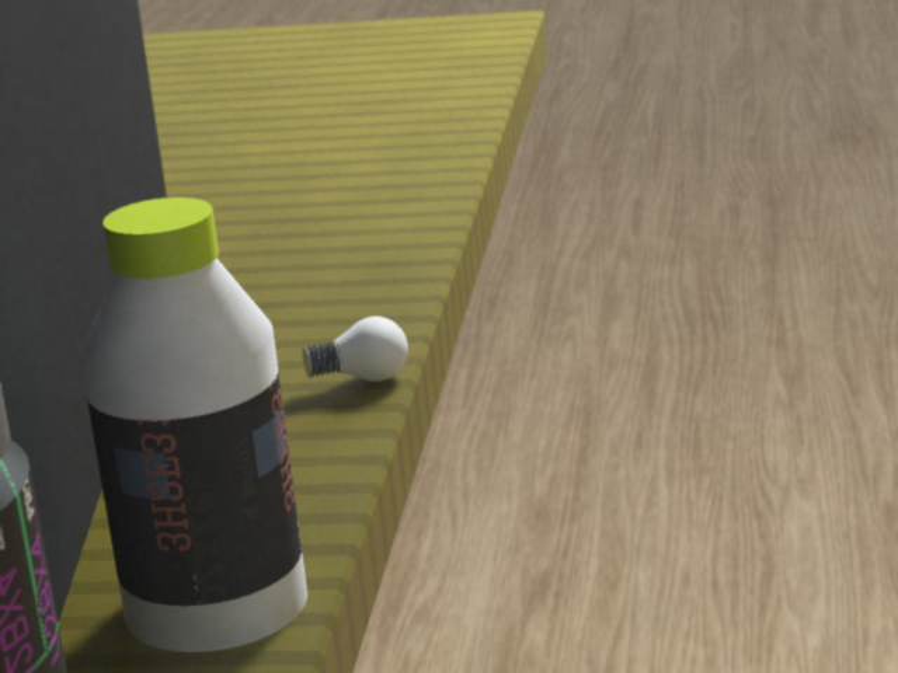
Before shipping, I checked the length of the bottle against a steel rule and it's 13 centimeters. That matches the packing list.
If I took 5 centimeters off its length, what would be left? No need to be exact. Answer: 8 centimeters
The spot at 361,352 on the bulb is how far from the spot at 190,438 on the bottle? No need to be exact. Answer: 19 centimeters
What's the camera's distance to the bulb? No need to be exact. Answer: 76 centimeters
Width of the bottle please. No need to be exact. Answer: 5 centimeters
